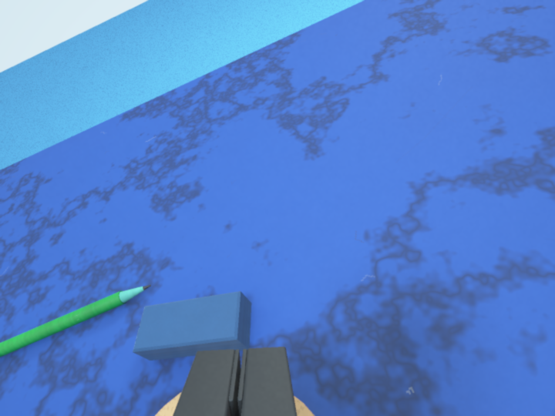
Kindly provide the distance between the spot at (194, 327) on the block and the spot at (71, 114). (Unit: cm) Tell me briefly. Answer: ~277.2 cm
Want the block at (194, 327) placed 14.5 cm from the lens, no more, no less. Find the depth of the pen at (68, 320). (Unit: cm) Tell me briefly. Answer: Looks like 19.6 cm.
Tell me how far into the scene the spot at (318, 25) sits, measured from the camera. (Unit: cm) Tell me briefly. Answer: I'd say 34.7 cm.
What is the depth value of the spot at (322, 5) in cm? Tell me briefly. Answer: 220 cm, roughly.
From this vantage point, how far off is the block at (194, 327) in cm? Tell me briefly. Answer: 15.6 cm, roughly.
